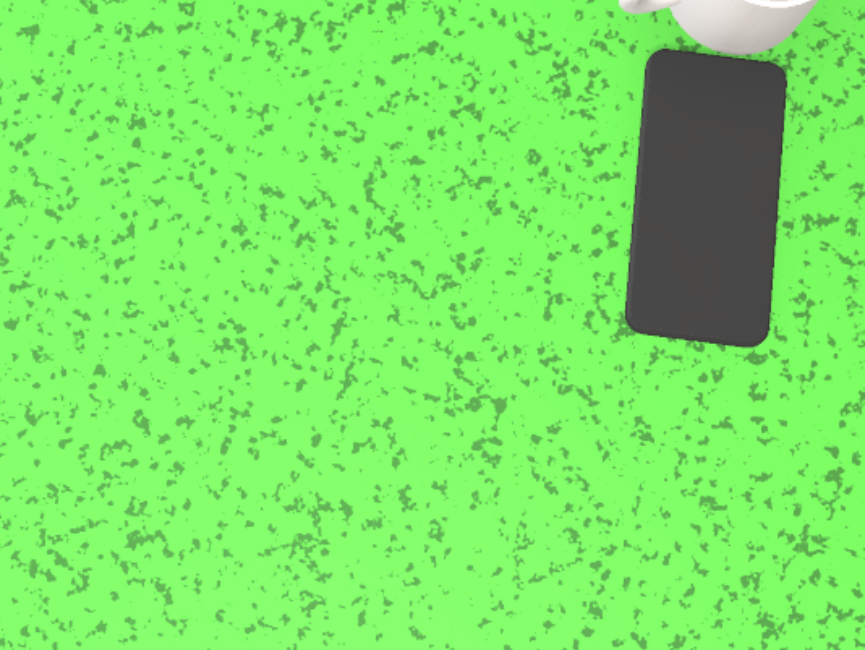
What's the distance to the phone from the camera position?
1.77 meters.
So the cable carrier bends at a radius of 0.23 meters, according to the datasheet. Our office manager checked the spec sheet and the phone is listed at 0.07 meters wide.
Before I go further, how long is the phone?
0.15 meters.
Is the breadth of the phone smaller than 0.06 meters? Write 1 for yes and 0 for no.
0
